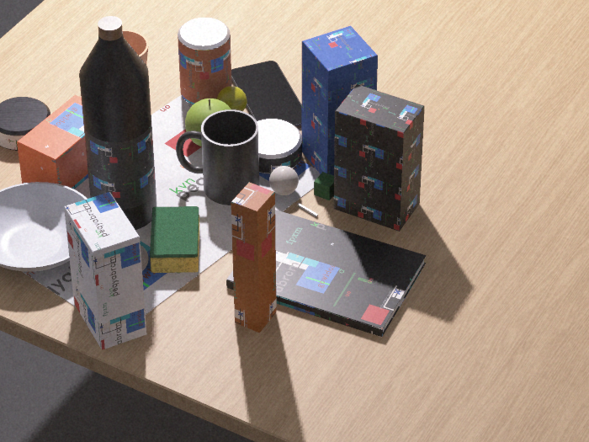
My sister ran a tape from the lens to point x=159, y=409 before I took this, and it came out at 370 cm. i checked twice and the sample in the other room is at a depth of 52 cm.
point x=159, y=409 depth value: 370 cm.
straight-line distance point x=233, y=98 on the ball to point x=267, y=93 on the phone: 8 cm.
